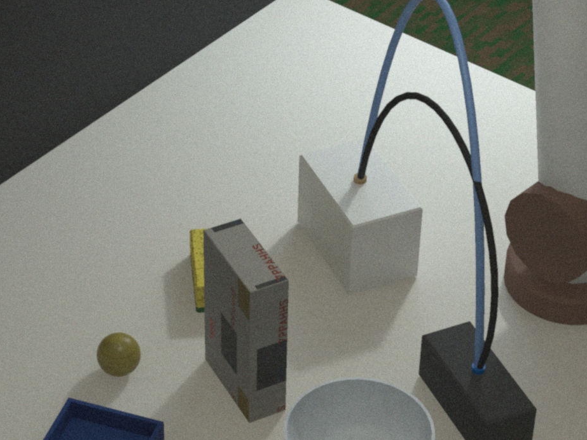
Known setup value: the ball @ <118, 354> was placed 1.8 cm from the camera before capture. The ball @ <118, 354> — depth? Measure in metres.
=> About 1.78 m, going by the photo. Is 1.8 cm a typo?
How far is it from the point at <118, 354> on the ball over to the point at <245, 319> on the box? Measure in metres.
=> 0.16 m
